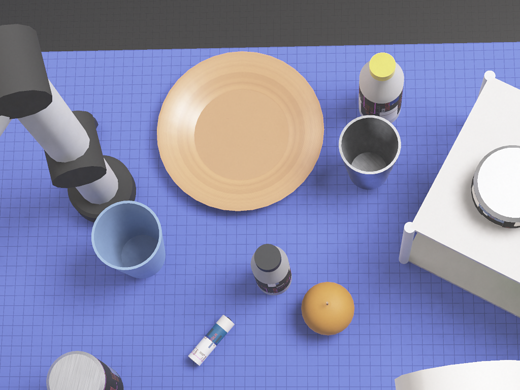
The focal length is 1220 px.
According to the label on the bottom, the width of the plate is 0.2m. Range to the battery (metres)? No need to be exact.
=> roughly 1.4m
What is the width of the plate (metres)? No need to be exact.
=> 0.2m
